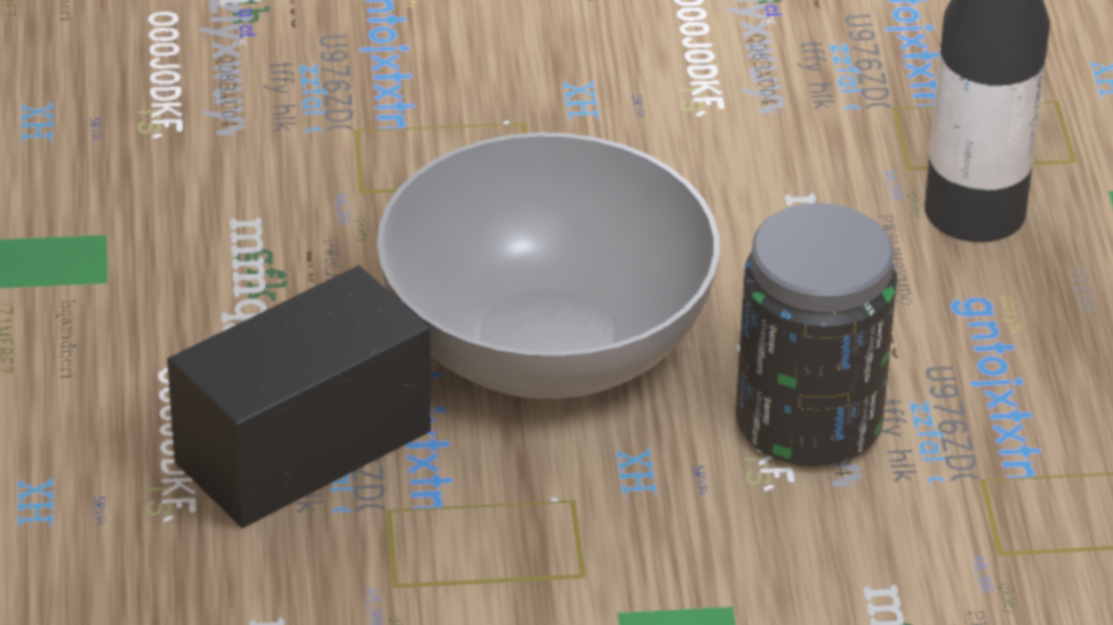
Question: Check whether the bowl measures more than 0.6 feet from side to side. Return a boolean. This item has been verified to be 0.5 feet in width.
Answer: false

